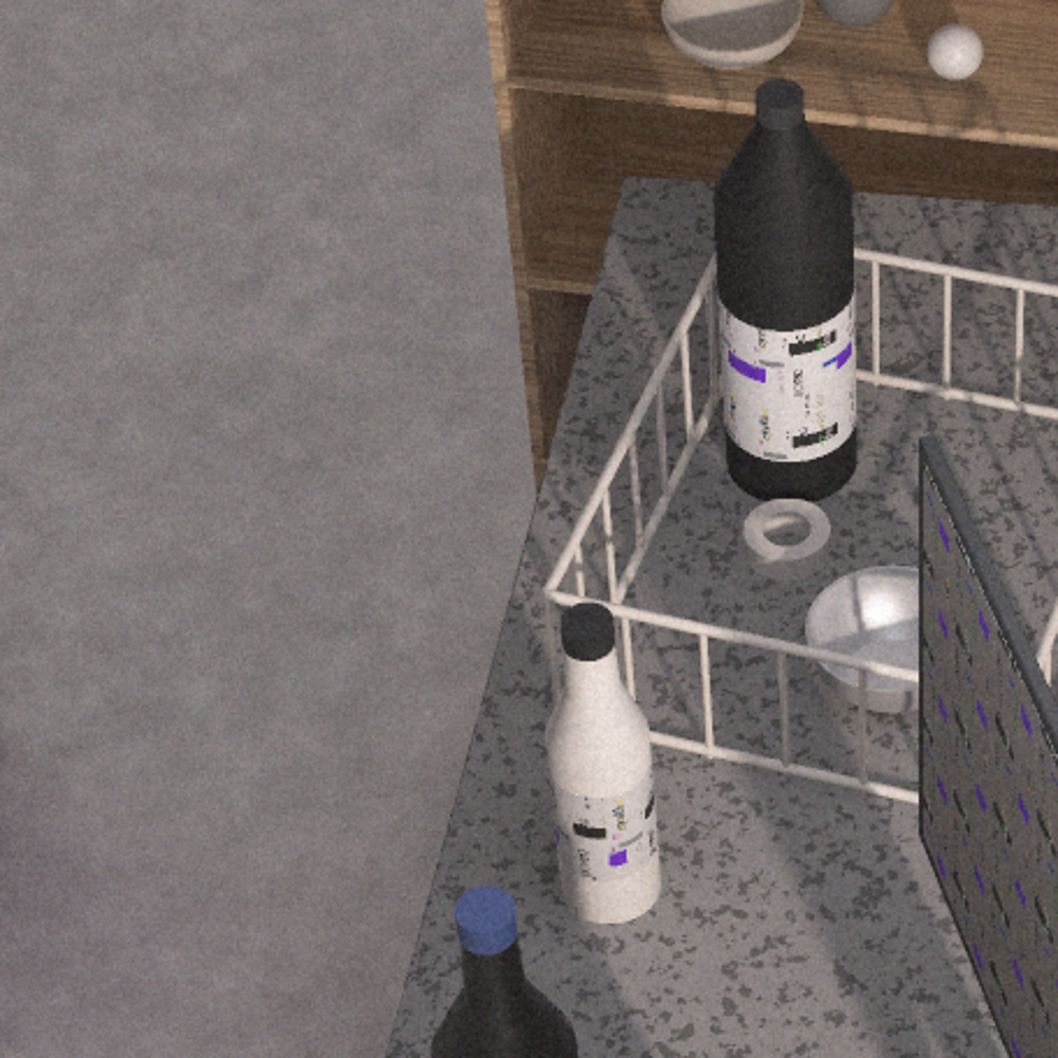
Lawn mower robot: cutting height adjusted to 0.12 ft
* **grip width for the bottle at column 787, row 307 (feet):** 0.3
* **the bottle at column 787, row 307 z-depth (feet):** 7.5
